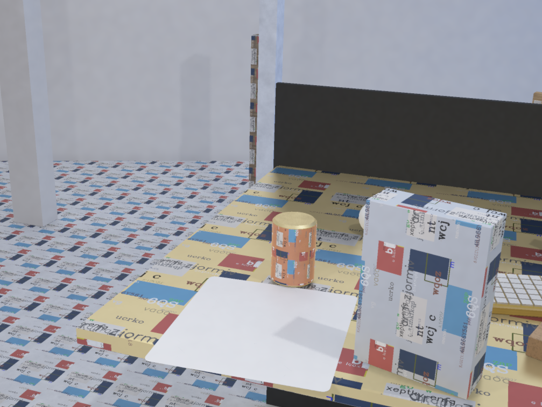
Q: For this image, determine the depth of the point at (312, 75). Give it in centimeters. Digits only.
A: 448.3
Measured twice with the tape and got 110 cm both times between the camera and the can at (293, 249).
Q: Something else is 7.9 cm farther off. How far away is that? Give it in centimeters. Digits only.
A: 117.9
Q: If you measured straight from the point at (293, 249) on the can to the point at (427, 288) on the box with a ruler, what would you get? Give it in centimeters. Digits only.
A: 31
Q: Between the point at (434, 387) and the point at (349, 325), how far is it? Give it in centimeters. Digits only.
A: 18.2
